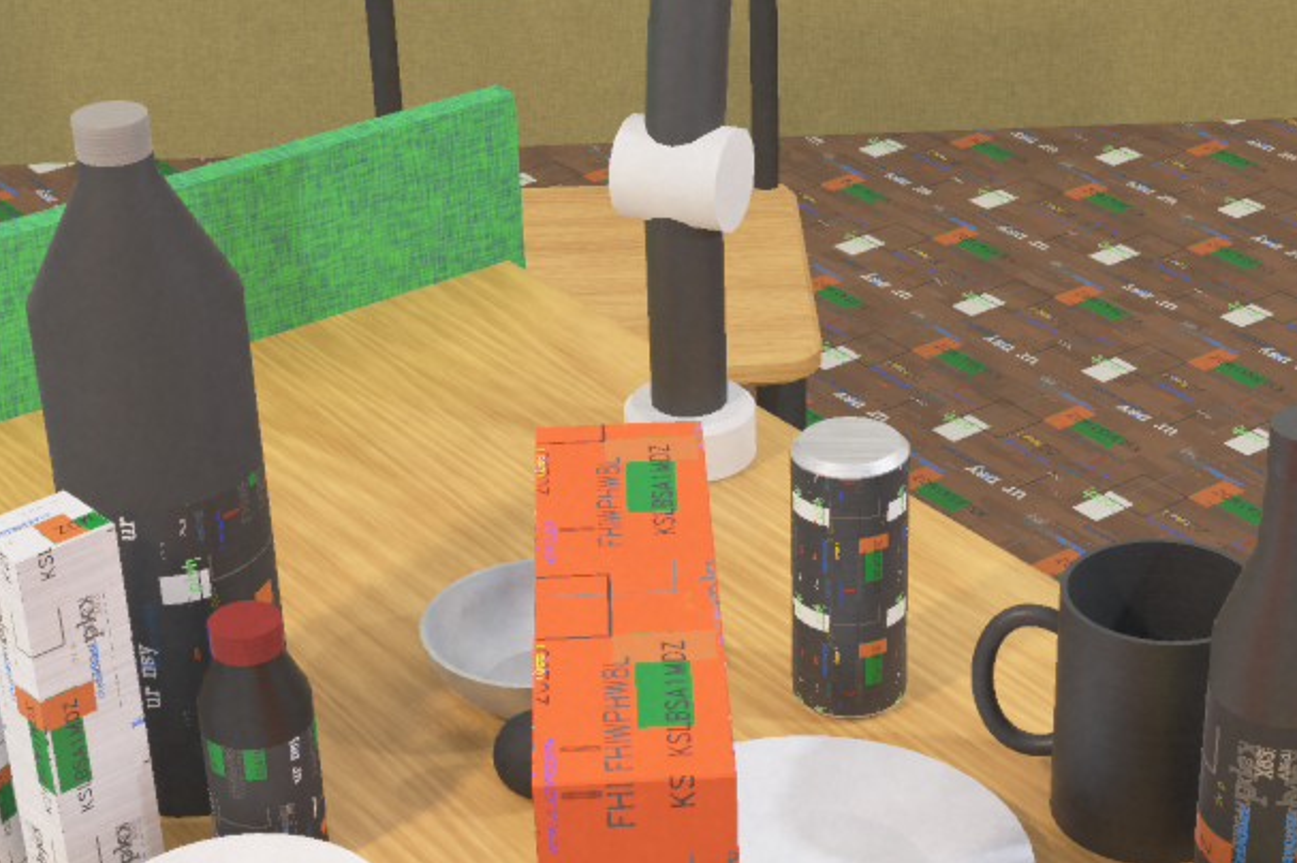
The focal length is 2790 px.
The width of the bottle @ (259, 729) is 0.045 m.
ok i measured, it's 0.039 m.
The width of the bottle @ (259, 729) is 0.039 m.
